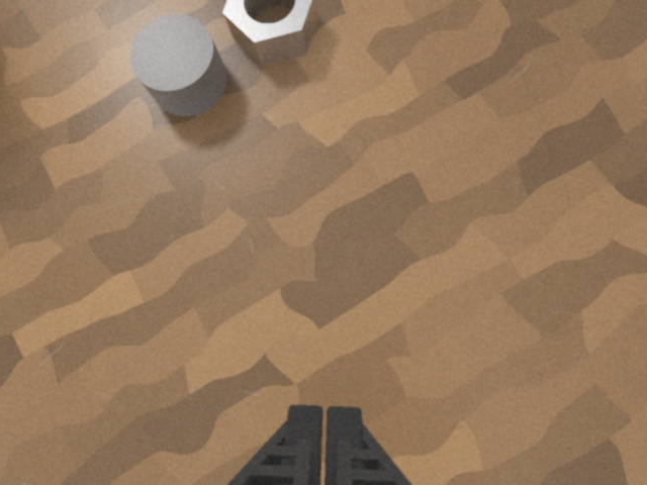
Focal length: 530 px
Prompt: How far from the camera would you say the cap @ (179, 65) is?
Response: The cap @ (179, 65) sits about 196 mm away.

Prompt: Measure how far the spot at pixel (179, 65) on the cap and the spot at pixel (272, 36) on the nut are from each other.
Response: Approximately 37 mm.

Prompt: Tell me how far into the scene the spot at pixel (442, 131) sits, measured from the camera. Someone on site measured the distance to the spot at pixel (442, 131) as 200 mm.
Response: You said it's 200 mm.

